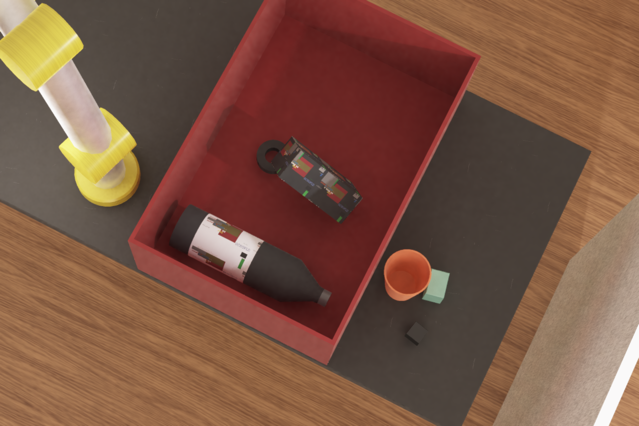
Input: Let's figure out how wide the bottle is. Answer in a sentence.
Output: I'd say 9 centimeters.
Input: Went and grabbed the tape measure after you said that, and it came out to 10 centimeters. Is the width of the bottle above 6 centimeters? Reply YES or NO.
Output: YES
